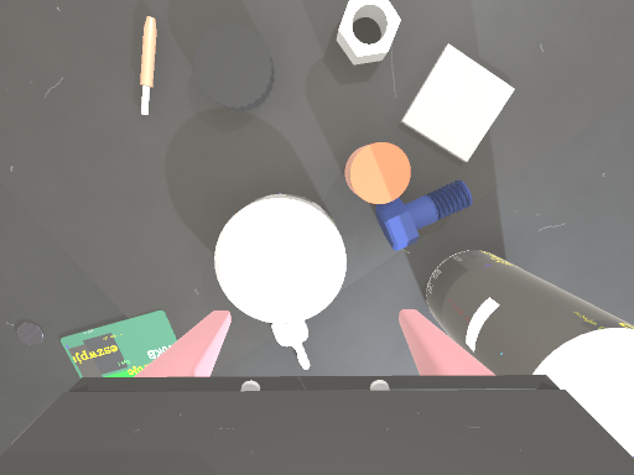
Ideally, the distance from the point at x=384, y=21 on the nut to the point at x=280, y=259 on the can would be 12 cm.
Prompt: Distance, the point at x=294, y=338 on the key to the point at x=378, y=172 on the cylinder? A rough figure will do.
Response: About 14 cm, straight-line.

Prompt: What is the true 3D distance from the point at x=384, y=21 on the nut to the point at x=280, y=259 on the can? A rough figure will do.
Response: It comes to 16 cm.

